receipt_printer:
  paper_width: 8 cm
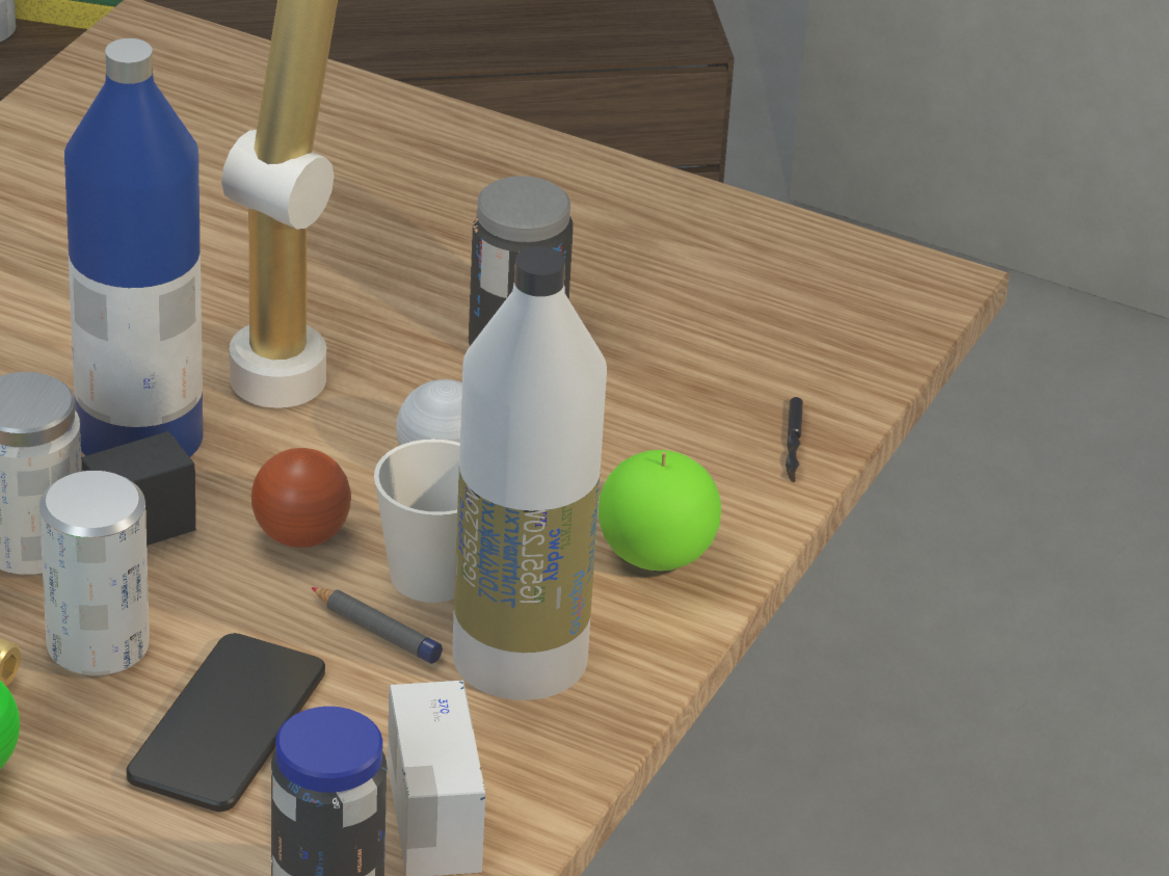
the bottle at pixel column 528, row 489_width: 9 cm
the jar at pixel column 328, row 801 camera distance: 216 cm
